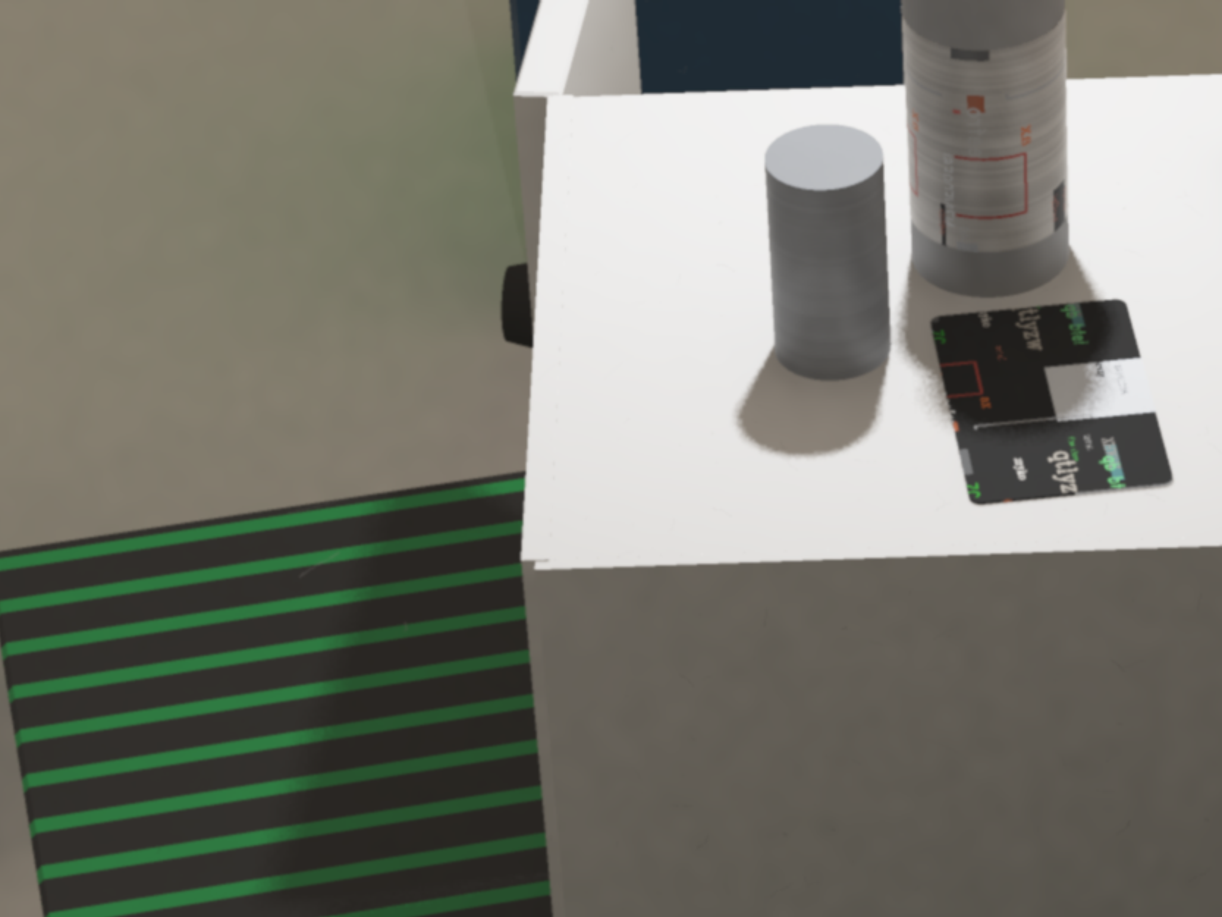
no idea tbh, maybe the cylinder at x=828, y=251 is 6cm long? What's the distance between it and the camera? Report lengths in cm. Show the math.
True size ≈ 6.9 cm
Edge pixels: (822, 123), (833, 380)
Size in pixels = √((833 - 822)² + (380 - 123)²) = 257 px
Focal length ≈ 6060 px
Distance from the camera = focal length · true size / size in pixels = 6060 · 6.9 / 257 = 162.7 cm
